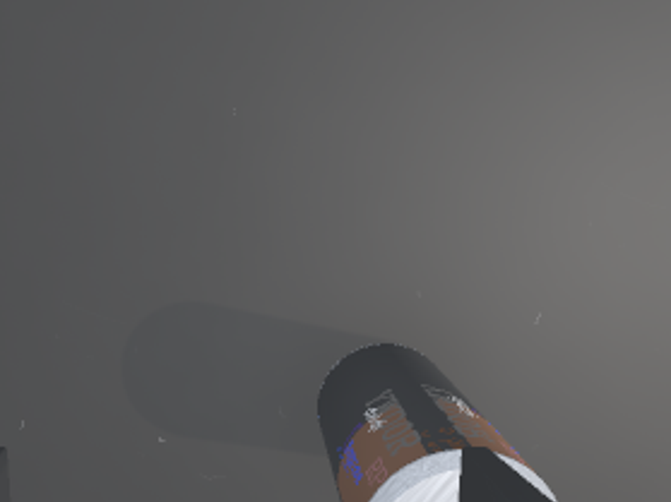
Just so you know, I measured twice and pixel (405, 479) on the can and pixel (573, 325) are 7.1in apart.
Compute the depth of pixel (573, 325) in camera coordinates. 13.7in
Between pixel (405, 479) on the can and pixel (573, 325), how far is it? 7.1in
